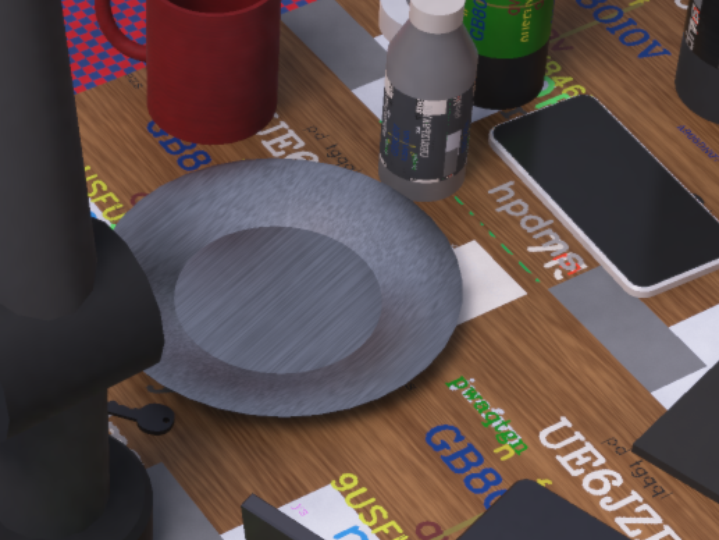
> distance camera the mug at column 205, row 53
approximately 1.54 metres
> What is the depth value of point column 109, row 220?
approximately 1.54 metres
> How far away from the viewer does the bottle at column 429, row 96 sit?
approximately 1.51 metres
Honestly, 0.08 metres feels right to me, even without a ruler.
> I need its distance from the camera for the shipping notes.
approximately 1.51 metres
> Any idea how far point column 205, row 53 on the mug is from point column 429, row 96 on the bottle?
approximately 0.13 metres
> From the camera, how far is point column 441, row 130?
approximately 1.53 metres
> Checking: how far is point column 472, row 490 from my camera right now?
approximately 1.41 metres
